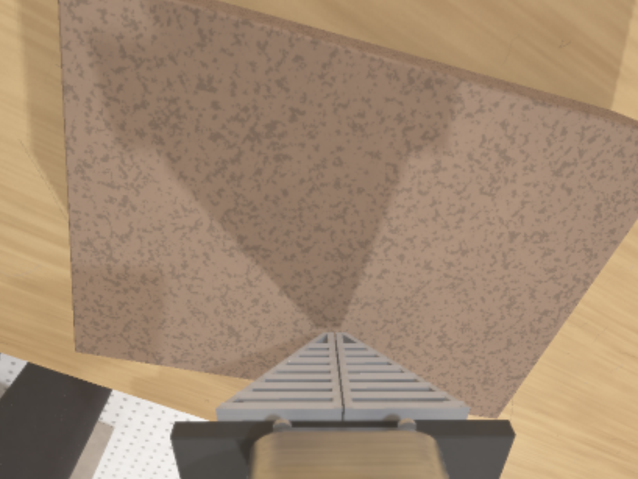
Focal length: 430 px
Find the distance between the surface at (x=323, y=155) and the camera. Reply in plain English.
Seen from the camera, the surface at (x=323, y=155) lies at a depth of 135 millimeters.
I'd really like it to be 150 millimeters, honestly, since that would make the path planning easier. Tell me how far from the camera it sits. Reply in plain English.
The surface at (x=323, y=155) has a depth from the camera of 135 millimeters.
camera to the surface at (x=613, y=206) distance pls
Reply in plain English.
The depth at the surface at (x=613, y=206) is 146 millimeters.
